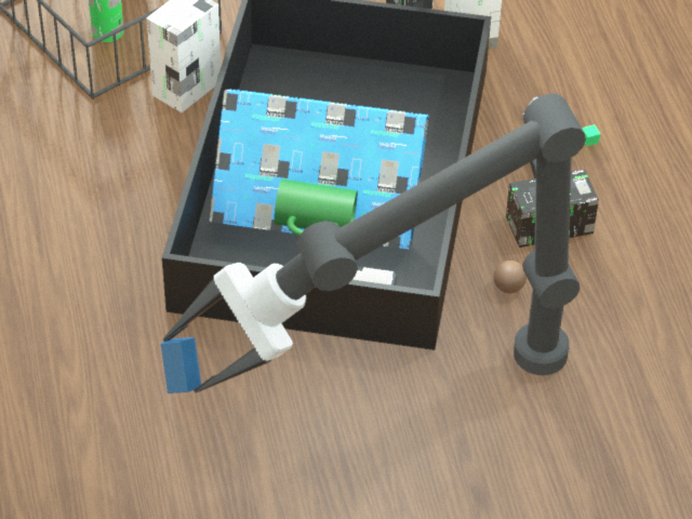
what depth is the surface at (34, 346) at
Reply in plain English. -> Looks like 2.95 m.
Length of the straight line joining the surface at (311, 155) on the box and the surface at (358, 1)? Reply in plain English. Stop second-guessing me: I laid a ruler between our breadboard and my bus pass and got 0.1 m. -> About 0.36 m.
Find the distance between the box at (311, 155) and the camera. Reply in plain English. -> I'd estimate 3.04 m.
